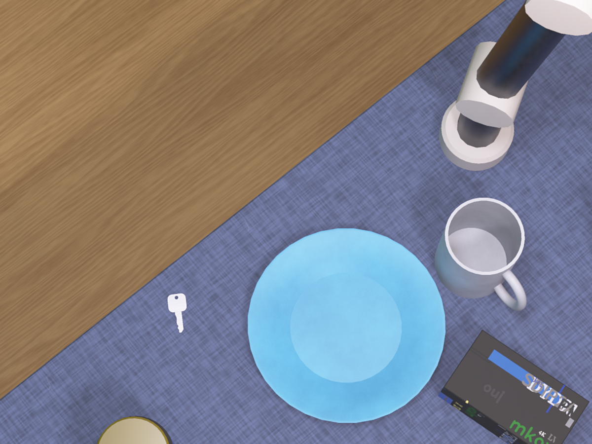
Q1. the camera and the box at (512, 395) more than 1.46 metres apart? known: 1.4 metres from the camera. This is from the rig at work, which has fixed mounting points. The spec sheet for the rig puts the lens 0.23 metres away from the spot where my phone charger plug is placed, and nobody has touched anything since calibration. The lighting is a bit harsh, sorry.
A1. no

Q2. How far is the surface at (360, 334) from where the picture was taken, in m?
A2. approx. 1.47 metres

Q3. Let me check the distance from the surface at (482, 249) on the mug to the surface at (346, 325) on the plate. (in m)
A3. approx. 0.15 metres

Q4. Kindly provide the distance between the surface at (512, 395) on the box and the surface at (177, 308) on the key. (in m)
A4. approx. 0.32 metres

